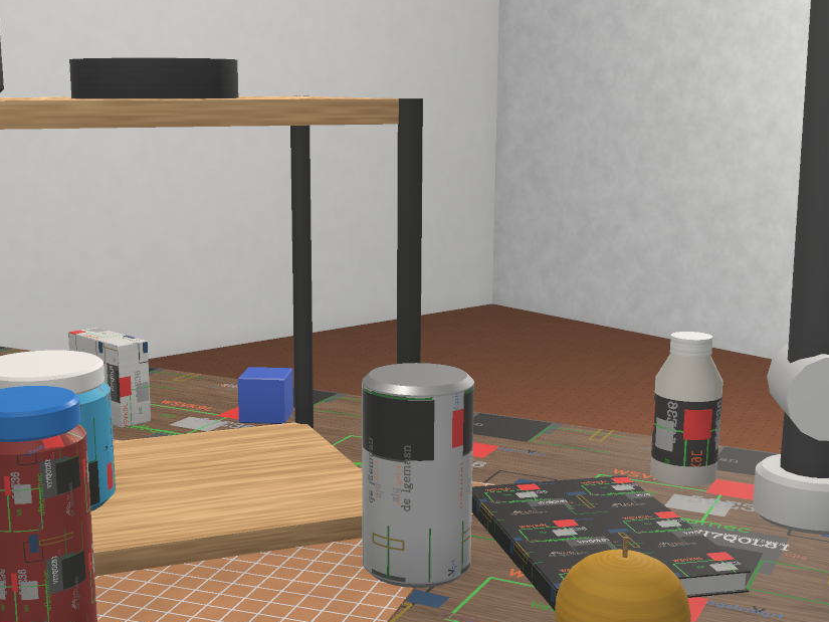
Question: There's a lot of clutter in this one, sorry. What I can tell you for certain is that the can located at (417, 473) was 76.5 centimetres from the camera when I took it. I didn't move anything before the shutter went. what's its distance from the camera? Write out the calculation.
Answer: Distance from the camera ≈ 76.5 cm (given)
So the depth is 76.5 cm.
